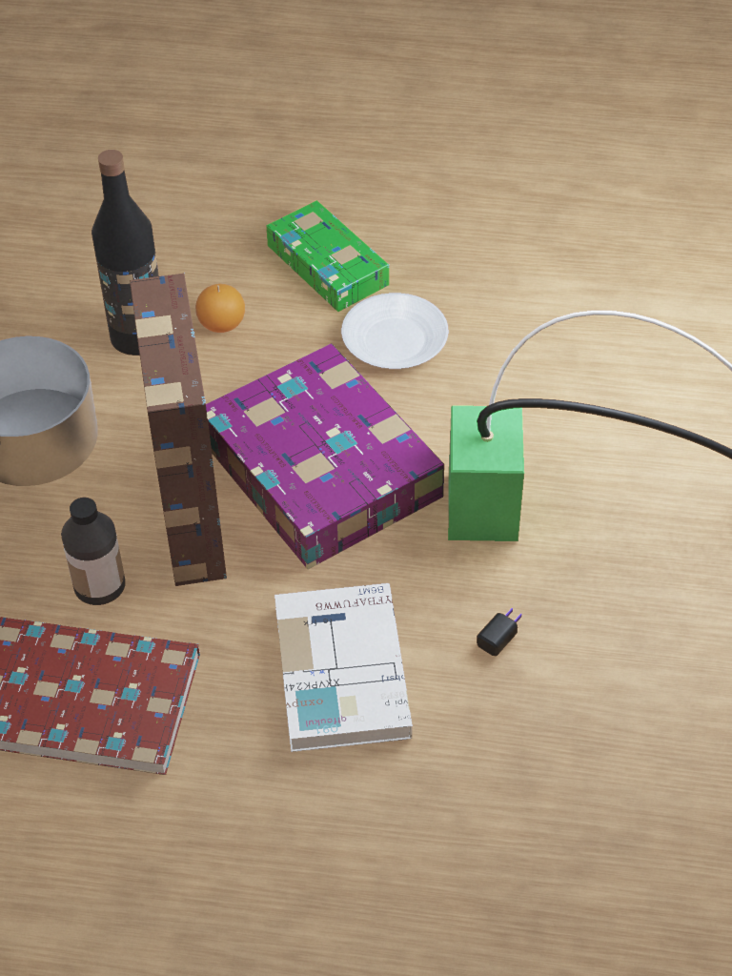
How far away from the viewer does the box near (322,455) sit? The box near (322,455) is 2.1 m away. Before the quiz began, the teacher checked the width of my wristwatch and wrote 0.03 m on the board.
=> 2.1 m
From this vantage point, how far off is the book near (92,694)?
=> around 1.93 m
